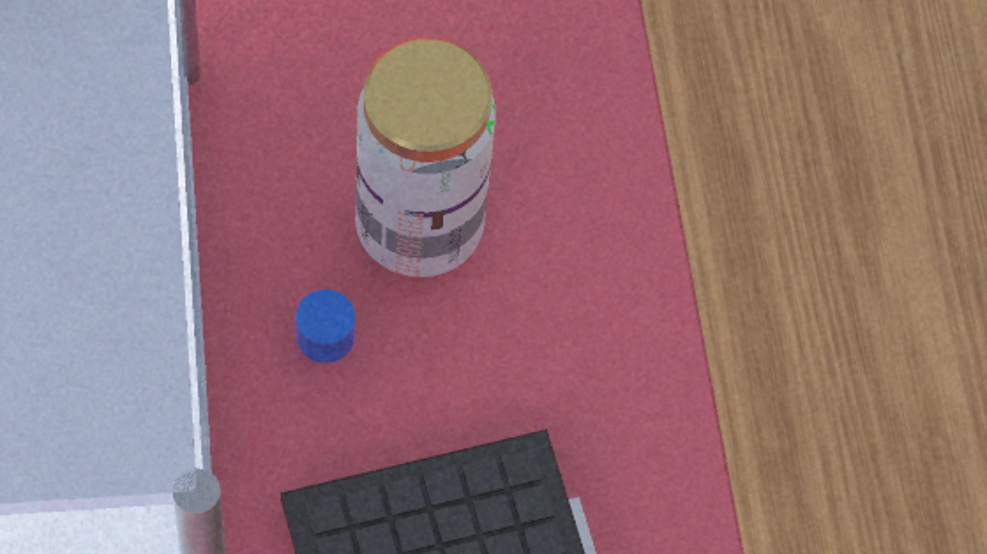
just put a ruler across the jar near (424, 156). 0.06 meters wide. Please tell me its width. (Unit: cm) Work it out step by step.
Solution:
Real size = 6.0 cm (from the question)
No estimate is needed, so the answer is 6.0 cm.
